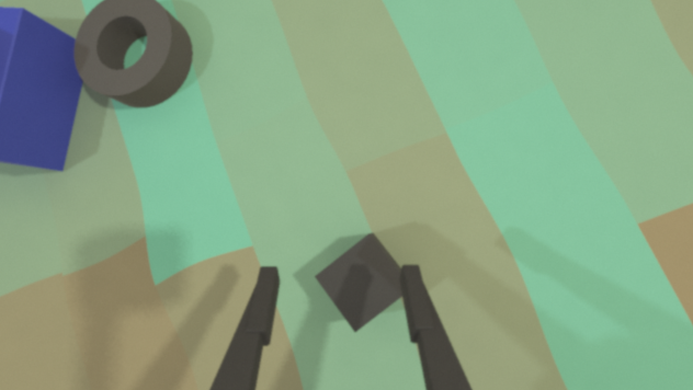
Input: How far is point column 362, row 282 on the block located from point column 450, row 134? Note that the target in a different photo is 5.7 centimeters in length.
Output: 8.8 centimeters
